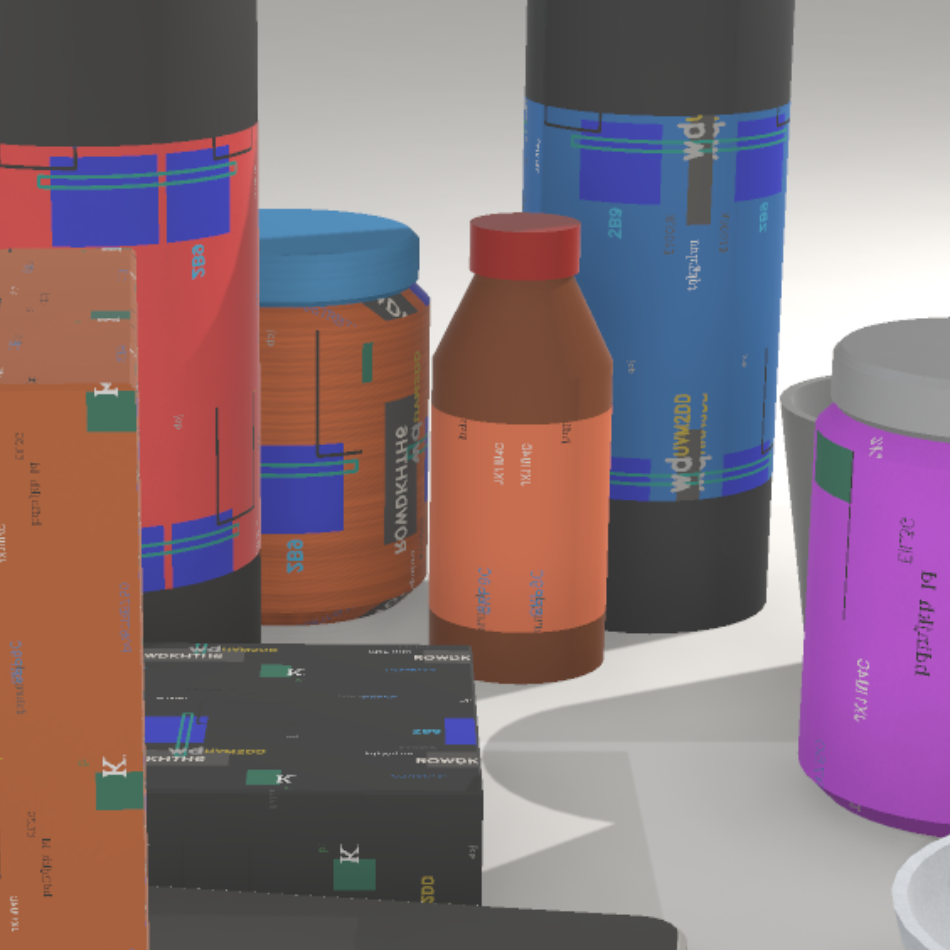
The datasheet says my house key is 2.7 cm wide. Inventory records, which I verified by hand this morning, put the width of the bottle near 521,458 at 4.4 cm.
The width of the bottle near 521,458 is 4.4 cm.
